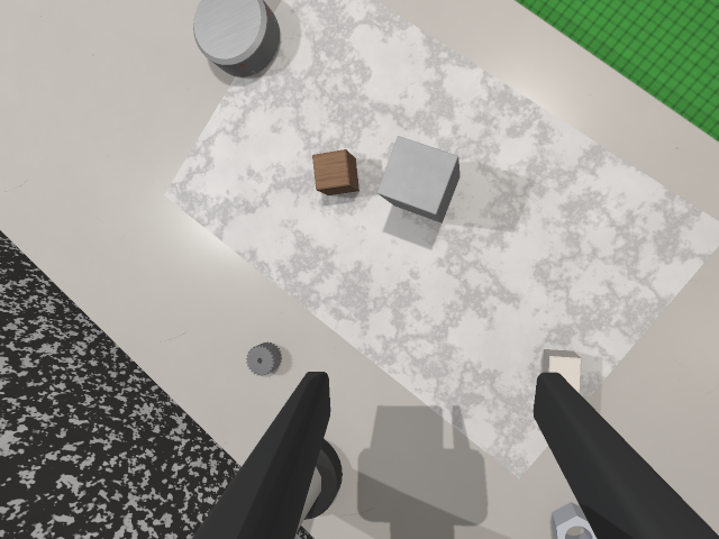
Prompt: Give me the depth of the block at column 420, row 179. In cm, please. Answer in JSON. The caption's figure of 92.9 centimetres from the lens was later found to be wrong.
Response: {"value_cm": 30.2}

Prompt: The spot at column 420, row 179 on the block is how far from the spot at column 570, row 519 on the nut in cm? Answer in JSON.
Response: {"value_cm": 34.8}

